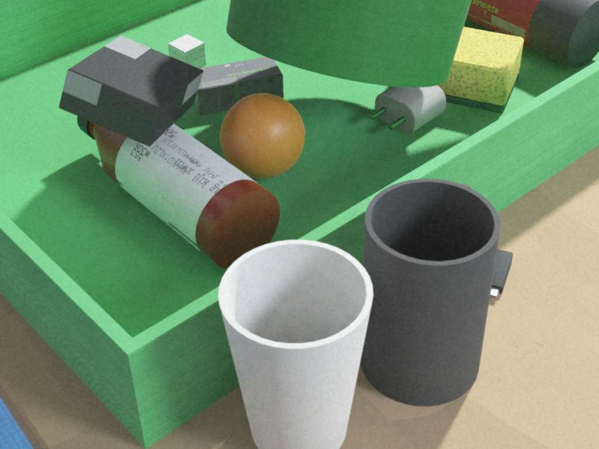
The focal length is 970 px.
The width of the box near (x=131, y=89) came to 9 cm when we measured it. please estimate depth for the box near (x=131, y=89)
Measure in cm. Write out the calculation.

Physical size ≈ 9.0 cm (from the question)
Opposite edges: (74, 65), (184, 112)
Size in pixels = √((184 - 74)² + (112 - 65)²) = 120 px
Depth = focal length × physical size / size in pixels = 970 × 9.0 / 120 = 72.8 cm
